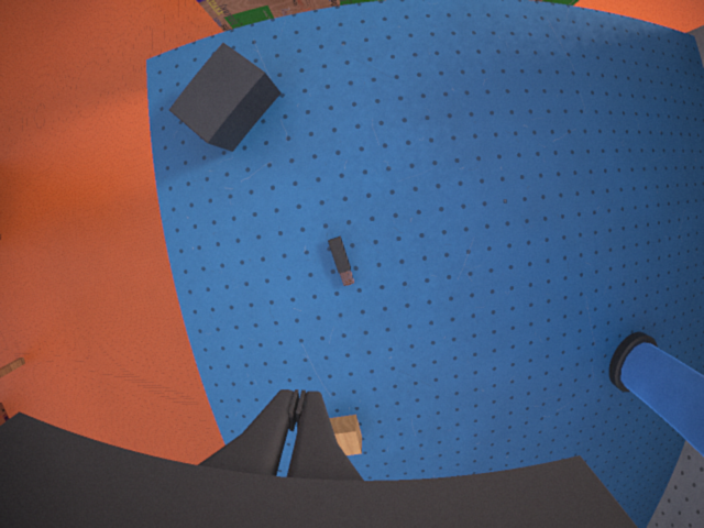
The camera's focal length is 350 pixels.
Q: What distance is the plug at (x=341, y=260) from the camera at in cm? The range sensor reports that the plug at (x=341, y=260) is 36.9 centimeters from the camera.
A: 36.9 centimeters
